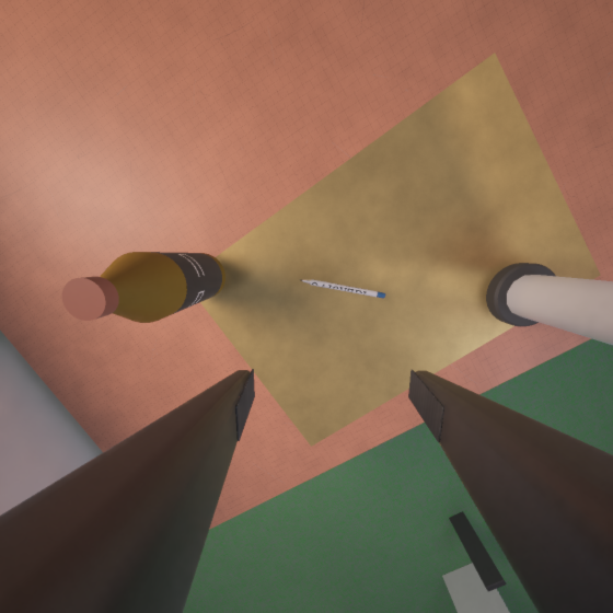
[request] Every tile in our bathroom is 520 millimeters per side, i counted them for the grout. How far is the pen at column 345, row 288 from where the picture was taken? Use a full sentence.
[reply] Seen from the camera, the pen at column 345, row 288 lies at a depth of 378 millimeters.
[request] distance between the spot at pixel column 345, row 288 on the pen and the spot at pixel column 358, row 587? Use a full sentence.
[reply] A straight line from the spot at pixel column 345, row 288 on the pen to the spot at pixel column 358, row 587 would be 2209 millimeters long.
